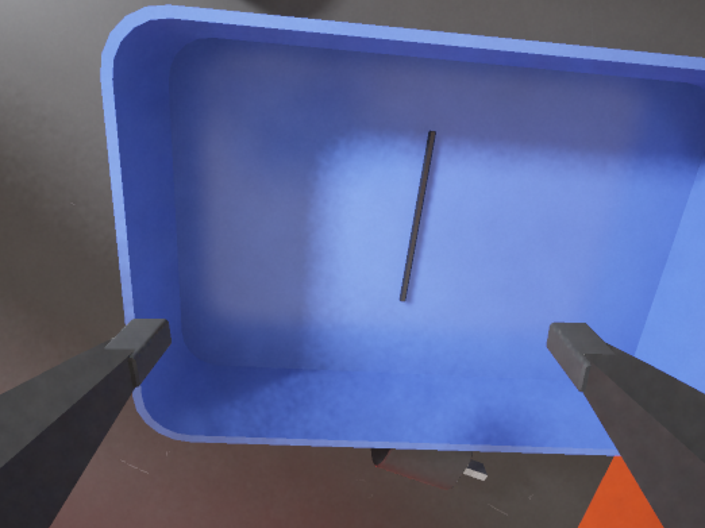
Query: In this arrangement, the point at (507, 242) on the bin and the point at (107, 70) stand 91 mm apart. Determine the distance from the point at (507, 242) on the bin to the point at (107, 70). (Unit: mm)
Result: 91
